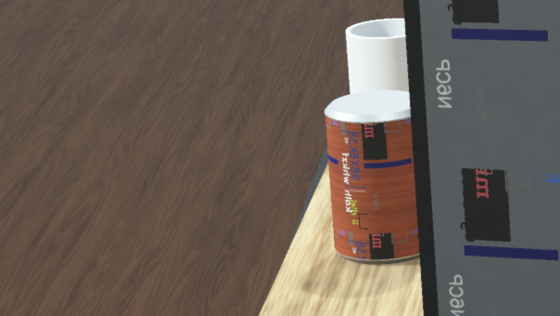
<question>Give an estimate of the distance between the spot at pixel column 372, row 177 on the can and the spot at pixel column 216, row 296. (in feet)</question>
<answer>7.8 feet</answer>
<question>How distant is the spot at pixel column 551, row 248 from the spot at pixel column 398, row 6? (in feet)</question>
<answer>15.6 feet</answer>
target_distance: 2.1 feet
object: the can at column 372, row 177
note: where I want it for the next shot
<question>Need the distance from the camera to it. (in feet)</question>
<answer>5.9 feet</answer>
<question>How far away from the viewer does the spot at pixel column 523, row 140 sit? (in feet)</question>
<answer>4.3 feet</answer>
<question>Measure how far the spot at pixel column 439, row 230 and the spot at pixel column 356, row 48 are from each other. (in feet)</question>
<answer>2.4 feet</answer>
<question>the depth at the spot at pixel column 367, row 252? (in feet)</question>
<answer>5.9 feet</answer>
